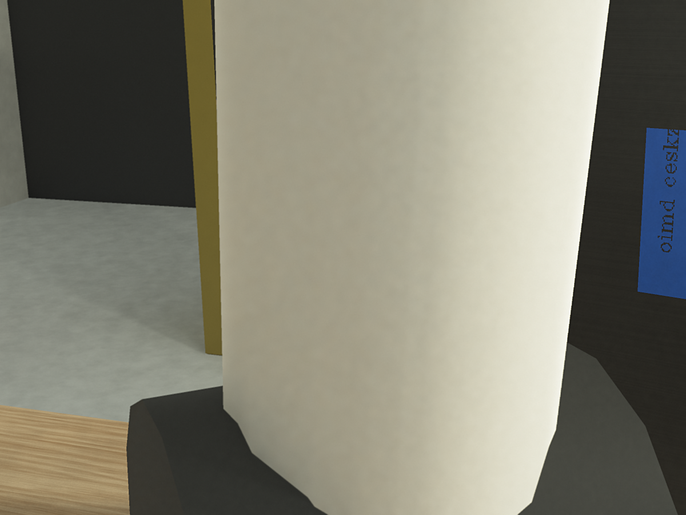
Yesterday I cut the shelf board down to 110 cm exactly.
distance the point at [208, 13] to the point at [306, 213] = 243.2 cm.
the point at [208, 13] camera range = 249.6 cm.
